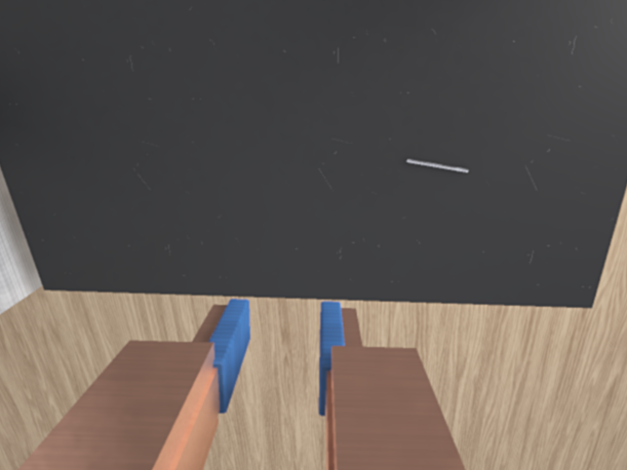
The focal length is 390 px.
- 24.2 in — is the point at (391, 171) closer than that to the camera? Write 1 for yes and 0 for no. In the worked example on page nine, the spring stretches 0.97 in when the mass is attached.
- 1
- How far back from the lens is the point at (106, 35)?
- The camera is separated from the point at (106, 35) by 14.8 in.
